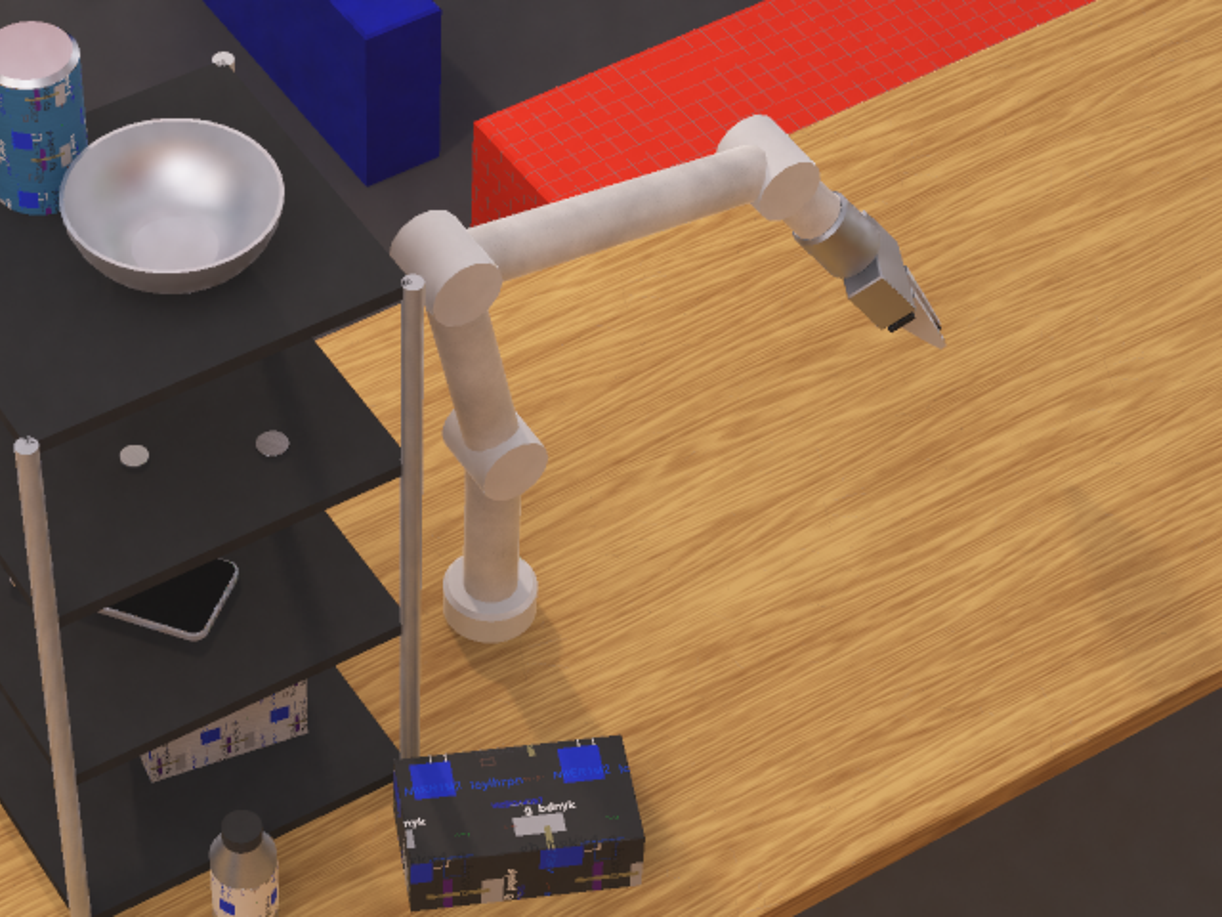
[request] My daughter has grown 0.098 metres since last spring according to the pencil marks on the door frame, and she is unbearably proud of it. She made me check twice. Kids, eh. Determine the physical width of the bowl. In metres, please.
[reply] The physical width of the bowl comes out to 0.15 metres.
